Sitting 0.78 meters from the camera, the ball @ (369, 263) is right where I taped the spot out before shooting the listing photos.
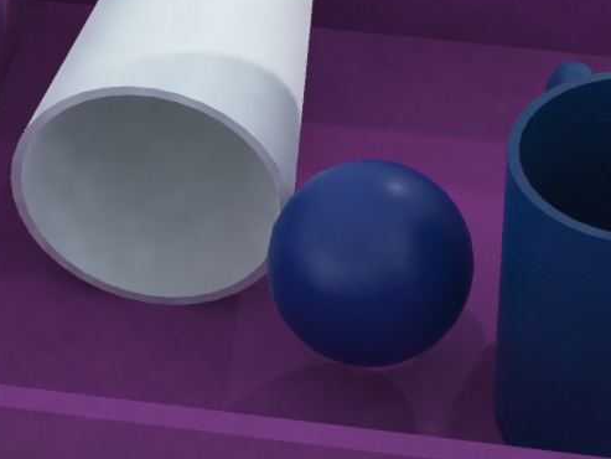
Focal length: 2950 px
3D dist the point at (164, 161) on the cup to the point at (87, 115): 0.03 meters.
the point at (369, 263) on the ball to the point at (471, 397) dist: 0.06 meters.
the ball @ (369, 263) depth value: 0.78 meters.
